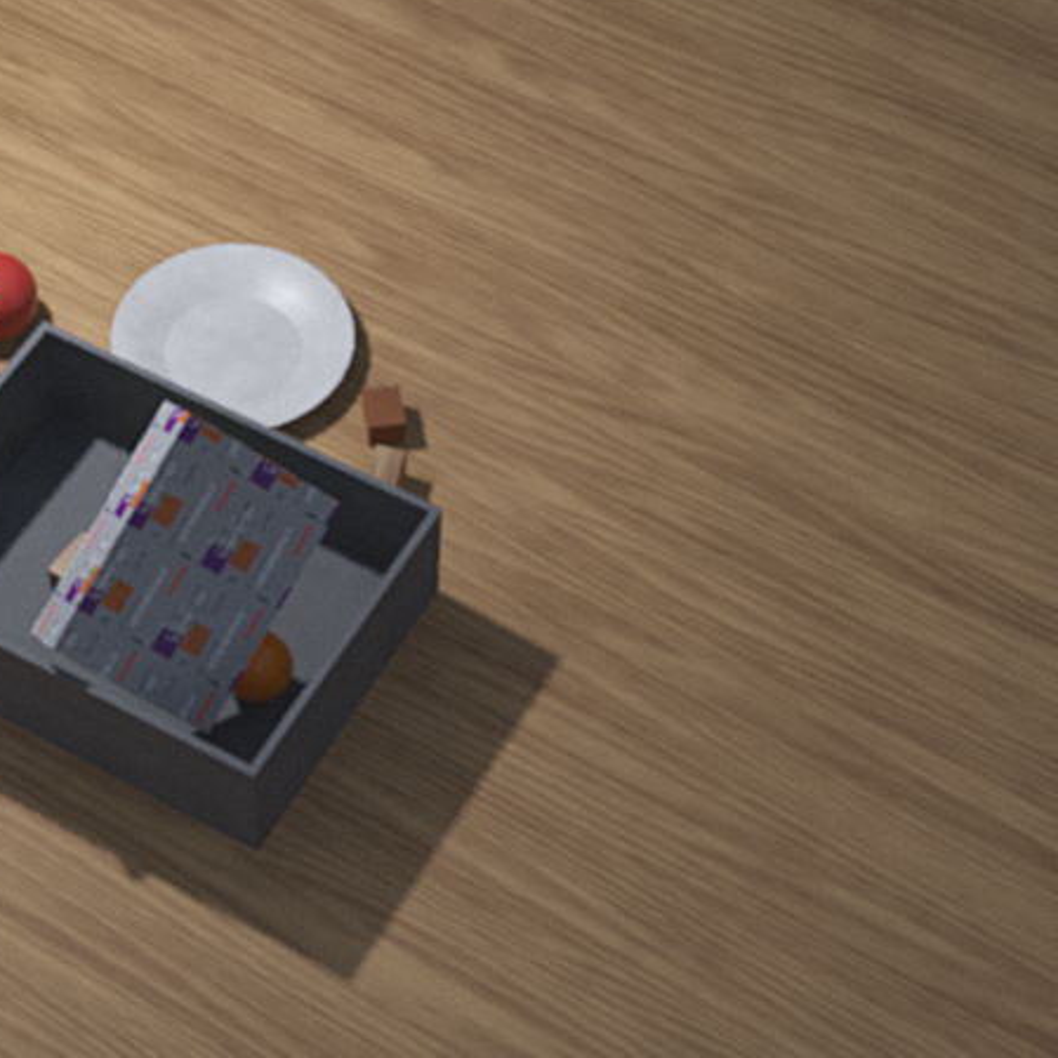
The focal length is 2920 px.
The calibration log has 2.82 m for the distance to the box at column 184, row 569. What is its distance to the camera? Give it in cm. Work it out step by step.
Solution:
Depth = 282.0 cm (your figure)
No estimate is needed, so the answer is 282.0 cm.
